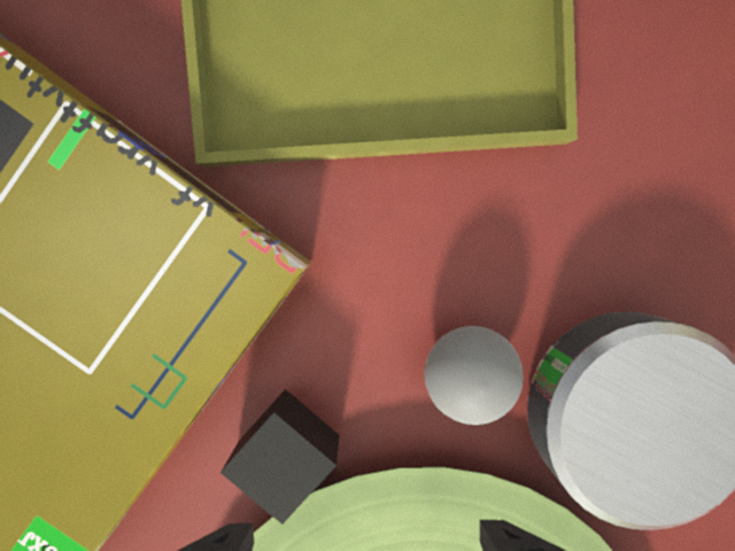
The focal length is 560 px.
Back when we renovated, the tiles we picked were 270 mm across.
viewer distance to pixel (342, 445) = 253 mm.
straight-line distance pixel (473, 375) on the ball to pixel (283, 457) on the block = 81 mm.
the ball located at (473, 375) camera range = 211 mm.
